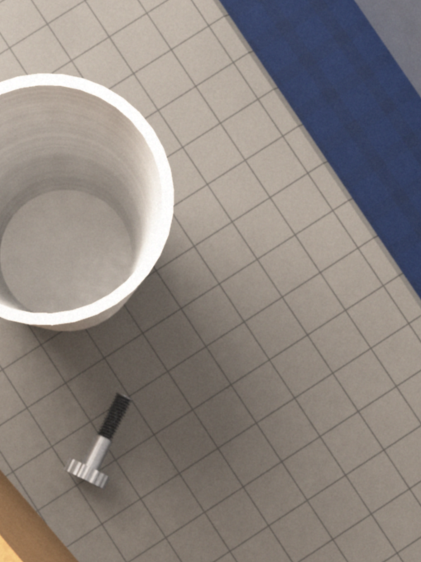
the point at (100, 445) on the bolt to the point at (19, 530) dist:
144 mm
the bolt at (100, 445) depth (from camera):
573 mm
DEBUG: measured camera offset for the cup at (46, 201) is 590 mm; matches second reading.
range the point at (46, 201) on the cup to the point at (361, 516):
142 mm
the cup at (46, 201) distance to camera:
590 mm
